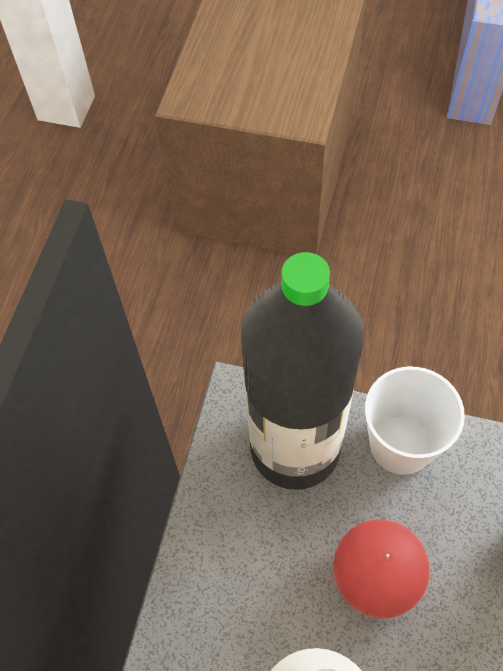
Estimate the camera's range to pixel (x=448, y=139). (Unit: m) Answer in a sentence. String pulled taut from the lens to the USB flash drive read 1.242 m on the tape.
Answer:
Pixel (x=448, y=139) is at a depth of 2.014 m.
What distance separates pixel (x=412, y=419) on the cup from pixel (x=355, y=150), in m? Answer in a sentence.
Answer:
In the real scene, pixel (x=412, y=419) on the cup and pixel (x=355, y=150) are separated by 1.35 m, point to point.
